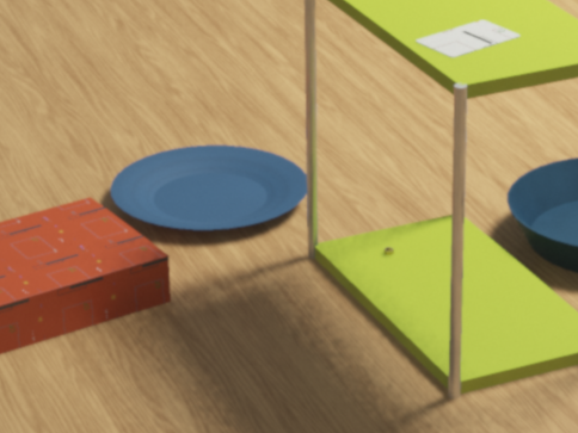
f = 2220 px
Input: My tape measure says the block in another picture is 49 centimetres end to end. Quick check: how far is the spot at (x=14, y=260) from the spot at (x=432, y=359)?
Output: They're about 45 centimetres apart.
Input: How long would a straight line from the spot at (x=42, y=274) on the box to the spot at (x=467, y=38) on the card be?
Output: Around 50 centimetres.
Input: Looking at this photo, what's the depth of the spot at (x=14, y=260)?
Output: 227 centimetres or so.
